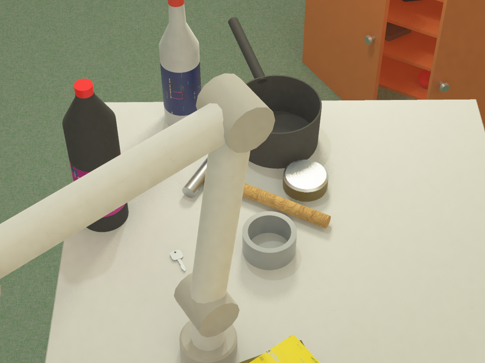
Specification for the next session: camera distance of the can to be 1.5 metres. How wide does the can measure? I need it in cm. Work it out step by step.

Depth ≈ 174.6 cm
Endpoints: (283, 179), (327, 182)
Size in pixels = sqrt((327 - 283)^2 + (182 - 179)^2) = 44 px
Focal length ≈ 940 px
Actual size = depth * size in pixels / focal length = 174.6 * 44 / 940 = 8.2 cm
